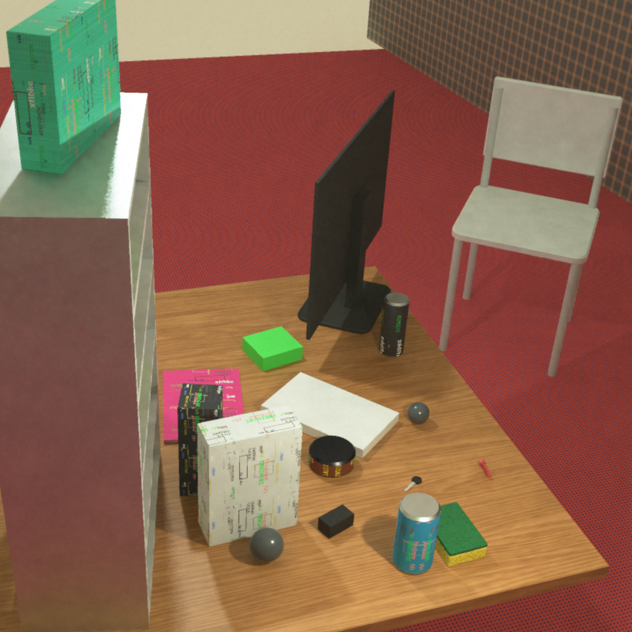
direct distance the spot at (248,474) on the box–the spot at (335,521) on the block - 0.183 meters
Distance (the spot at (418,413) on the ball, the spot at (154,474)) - 0.512 meters
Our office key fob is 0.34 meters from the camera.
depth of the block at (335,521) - 1.67 meters
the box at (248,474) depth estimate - 1.594 meters
